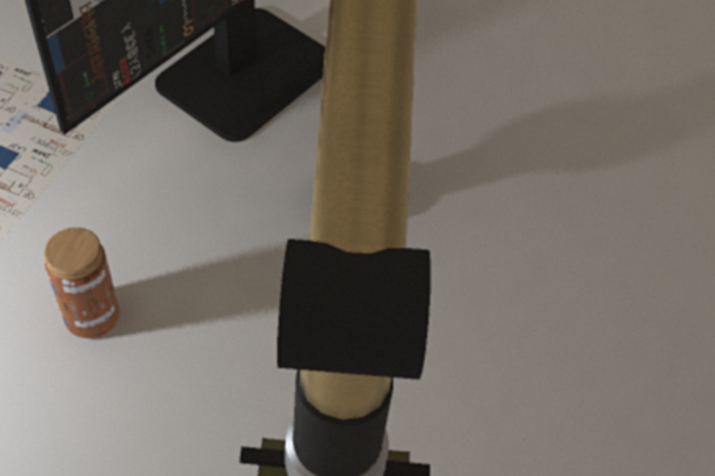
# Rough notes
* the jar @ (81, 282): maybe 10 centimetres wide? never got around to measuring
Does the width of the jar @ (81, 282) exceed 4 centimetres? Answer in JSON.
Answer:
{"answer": true}
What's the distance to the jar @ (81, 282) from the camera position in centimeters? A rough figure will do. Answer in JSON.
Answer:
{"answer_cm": 106}
